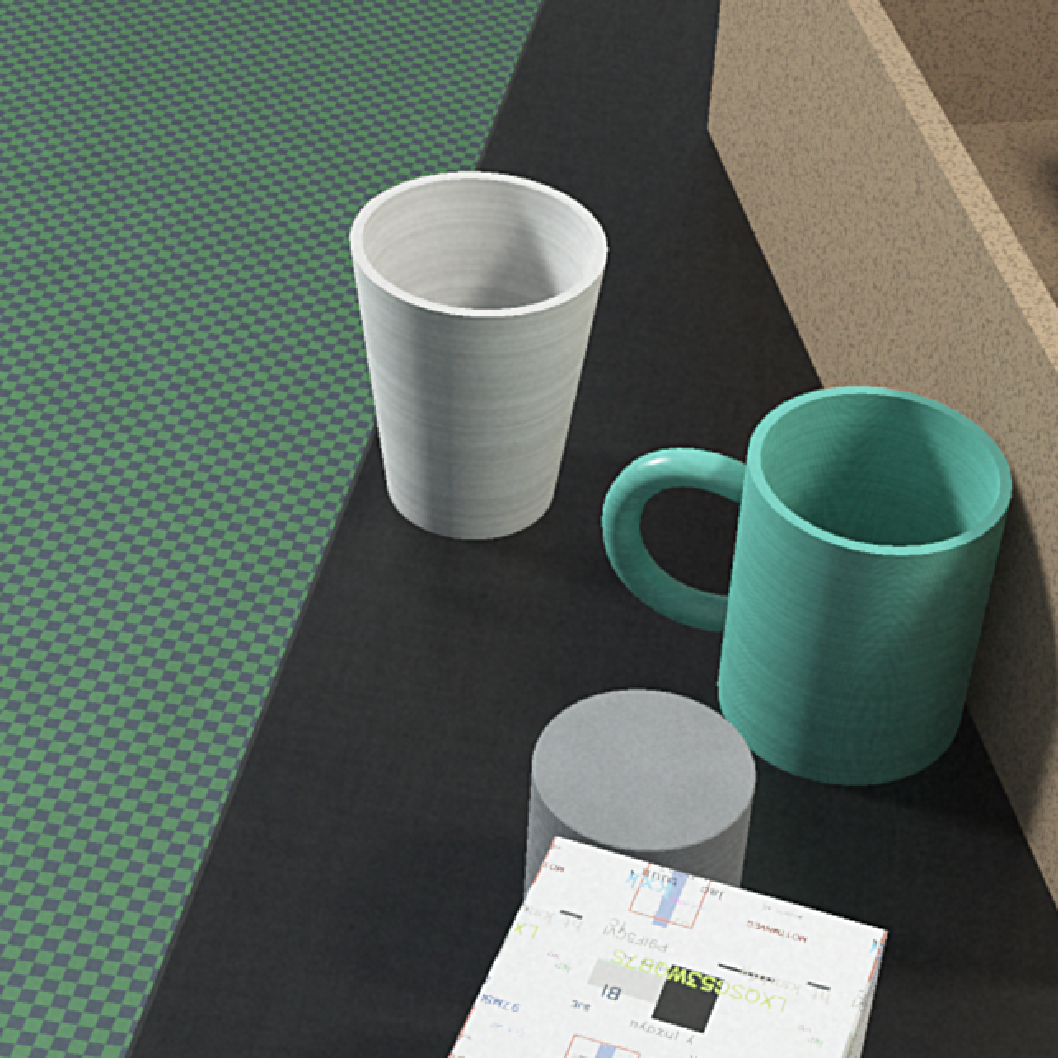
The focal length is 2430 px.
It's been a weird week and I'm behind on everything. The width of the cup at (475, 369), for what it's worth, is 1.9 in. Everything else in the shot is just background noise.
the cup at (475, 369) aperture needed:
1.9 in
